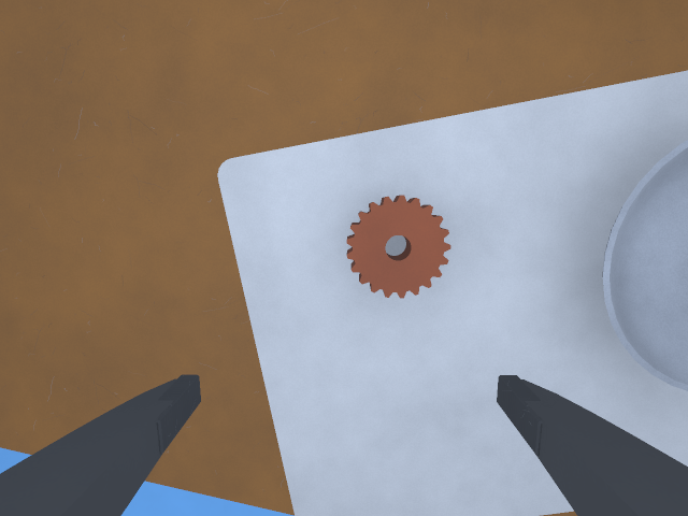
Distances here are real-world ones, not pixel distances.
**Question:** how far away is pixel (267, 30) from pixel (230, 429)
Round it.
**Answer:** 22 centimetres

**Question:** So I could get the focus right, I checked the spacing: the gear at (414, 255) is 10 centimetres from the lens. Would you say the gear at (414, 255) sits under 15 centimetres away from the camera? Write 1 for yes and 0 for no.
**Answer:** 1

